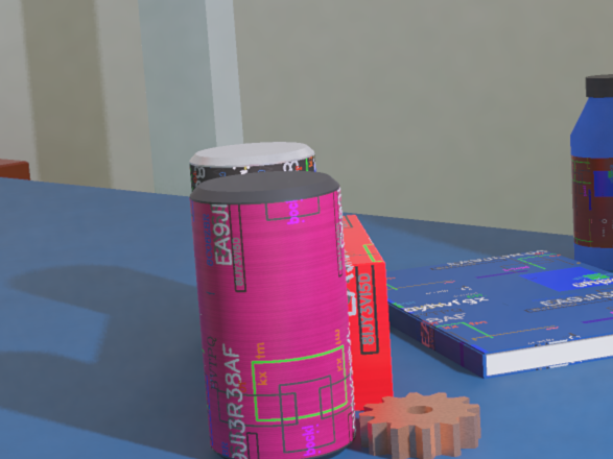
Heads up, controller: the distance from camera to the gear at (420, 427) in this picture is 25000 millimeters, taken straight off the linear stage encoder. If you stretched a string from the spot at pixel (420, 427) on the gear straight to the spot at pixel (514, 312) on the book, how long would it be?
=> 207 millimeters.
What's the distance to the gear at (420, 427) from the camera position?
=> Roughly 616 millimeters. The 25000 millimeters figure must have the wrong number or unit.
